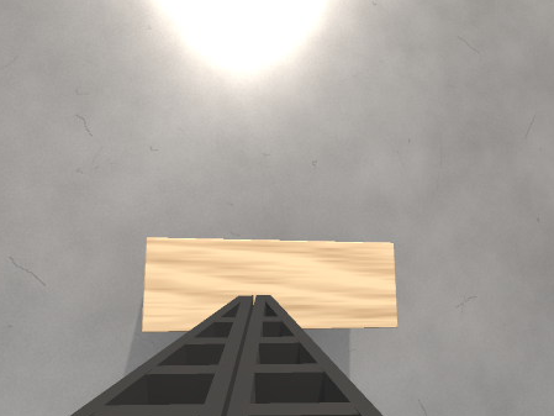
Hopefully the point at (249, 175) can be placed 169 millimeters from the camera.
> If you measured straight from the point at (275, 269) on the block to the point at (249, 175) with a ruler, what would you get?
Approx. 67 millimeters.
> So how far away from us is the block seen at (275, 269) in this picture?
Approx. 160 millimeters.
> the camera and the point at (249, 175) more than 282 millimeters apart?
No.
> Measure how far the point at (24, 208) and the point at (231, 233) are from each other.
Approx. 86 millimeters.
